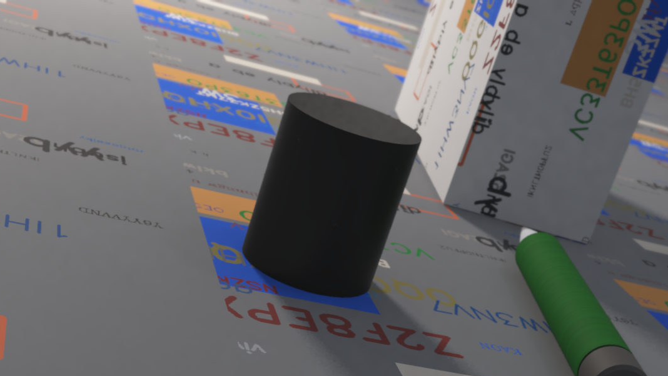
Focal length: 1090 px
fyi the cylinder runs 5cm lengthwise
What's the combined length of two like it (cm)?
10
